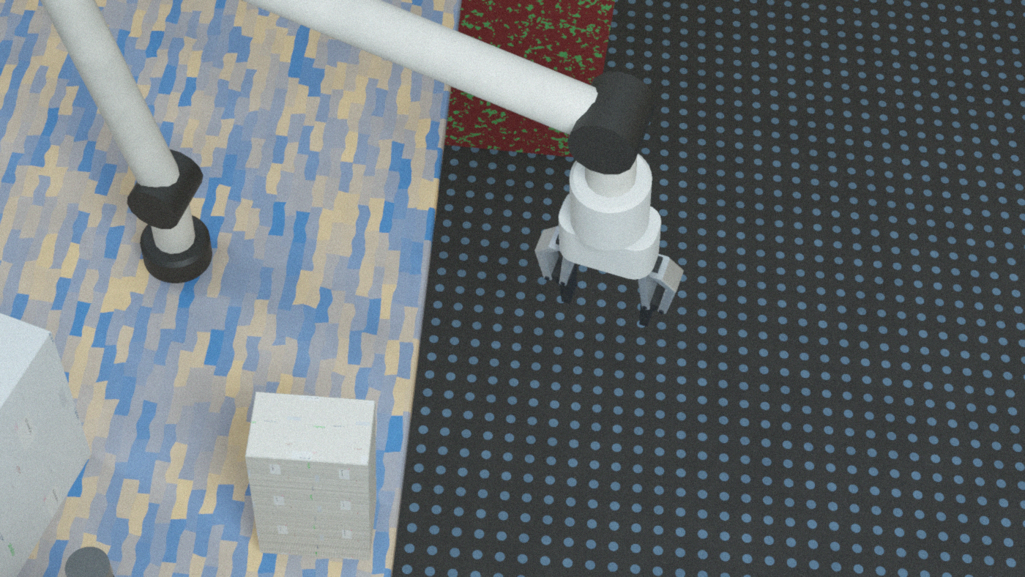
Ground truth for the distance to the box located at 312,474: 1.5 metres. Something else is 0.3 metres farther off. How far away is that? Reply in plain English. That comes to 1.8 metres.
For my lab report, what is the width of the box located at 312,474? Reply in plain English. 0.12 metres
